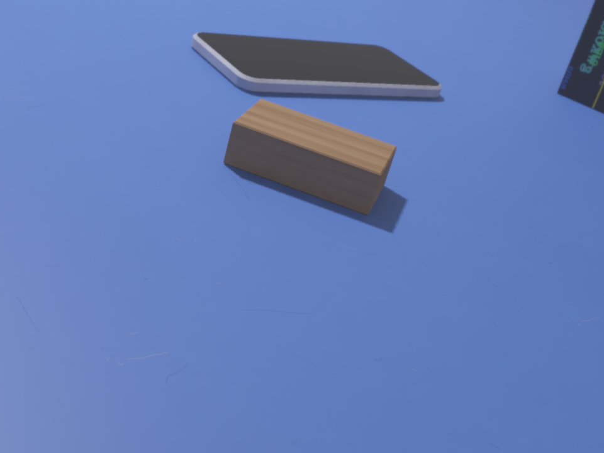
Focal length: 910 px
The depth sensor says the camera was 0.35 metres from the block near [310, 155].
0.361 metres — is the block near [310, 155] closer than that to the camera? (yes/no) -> yes
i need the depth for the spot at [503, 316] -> 0.312 metres
